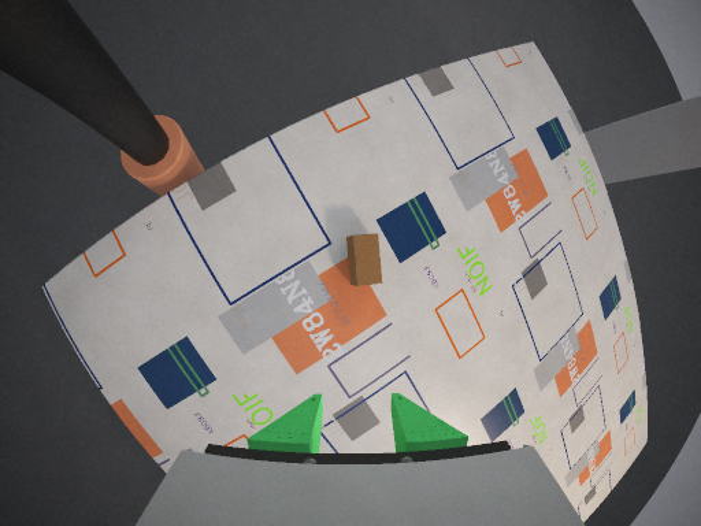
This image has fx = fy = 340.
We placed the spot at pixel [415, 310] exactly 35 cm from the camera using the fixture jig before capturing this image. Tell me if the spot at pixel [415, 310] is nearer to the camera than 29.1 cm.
no
